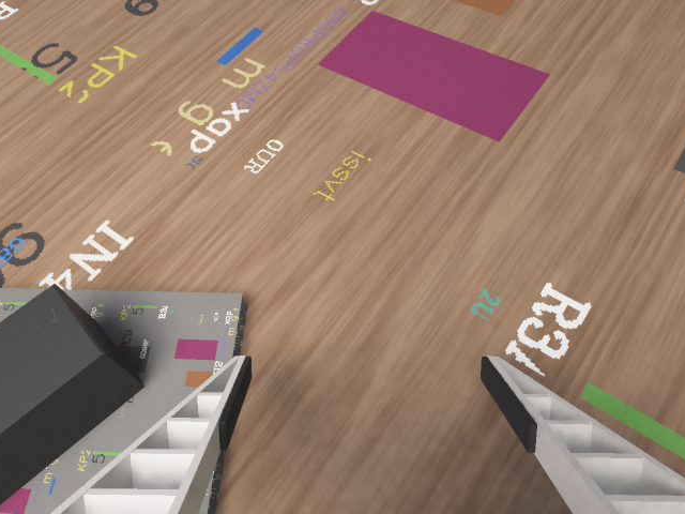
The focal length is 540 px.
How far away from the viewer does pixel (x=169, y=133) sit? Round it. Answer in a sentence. Pixel (x=169, y=133) has a depth from the camera of 26 centimetres.
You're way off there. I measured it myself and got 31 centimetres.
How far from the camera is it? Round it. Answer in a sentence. The depth of pixel (x=169, y=133) is 31 centimetres.
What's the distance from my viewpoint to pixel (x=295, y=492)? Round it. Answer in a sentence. Pixel (x=295, y=492) sits 21 centimetres from the camera.
